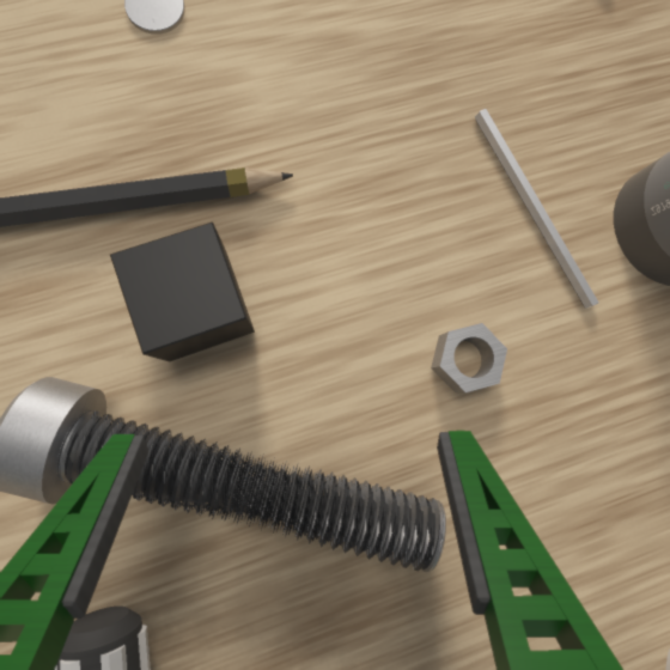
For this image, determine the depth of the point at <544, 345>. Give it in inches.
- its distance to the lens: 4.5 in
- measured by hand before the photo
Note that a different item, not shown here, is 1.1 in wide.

4.5 in

